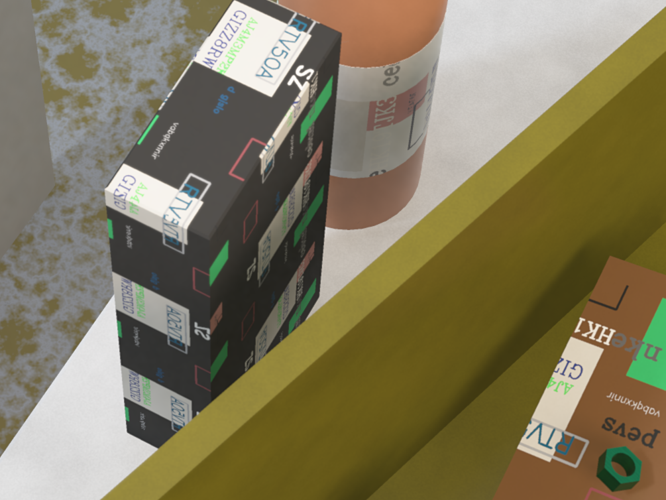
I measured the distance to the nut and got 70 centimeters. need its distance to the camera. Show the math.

Depth = 70.0 cm (your figure)
There's nothing to calculate: the depth is 70.0 cm.
